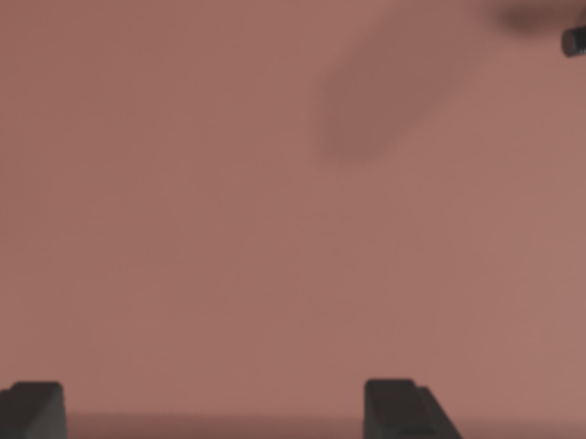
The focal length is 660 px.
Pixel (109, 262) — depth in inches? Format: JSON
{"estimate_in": 5.8}

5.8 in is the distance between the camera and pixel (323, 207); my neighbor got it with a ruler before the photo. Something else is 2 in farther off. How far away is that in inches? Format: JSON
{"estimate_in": 7.8}

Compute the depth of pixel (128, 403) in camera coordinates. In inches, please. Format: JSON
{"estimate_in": 6.1}

